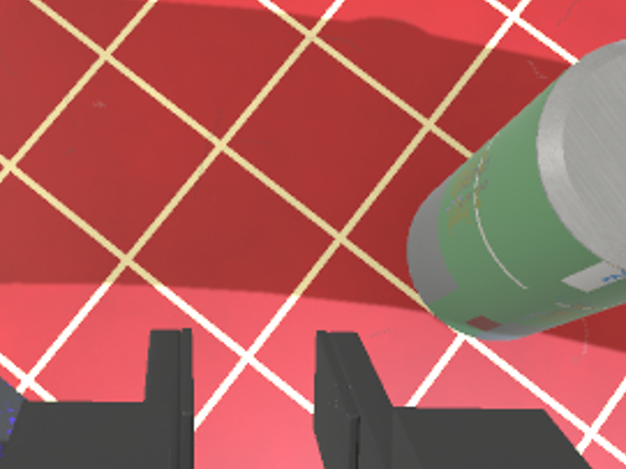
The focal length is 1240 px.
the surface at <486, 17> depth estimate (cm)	41.6
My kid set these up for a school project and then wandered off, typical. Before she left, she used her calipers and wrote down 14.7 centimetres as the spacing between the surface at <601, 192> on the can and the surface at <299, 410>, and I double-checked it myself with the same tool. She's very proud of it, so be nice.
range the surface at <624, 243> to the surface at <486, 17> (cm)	16.8
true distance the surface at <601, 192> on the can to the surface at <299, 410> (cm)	14.7
